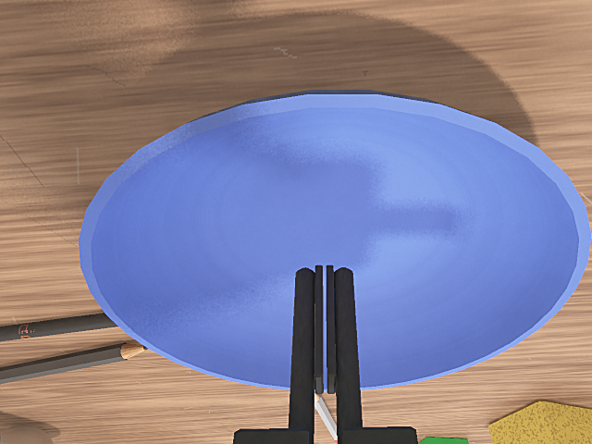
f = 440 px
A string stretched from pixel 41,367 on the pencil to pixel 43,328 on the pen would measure 1.8 inches.
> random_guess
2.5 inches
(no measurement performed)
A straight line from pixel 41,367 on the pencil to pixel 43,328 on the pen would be 1.8 inches long.
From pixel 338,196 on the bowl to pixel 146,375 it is 7.3 inches.
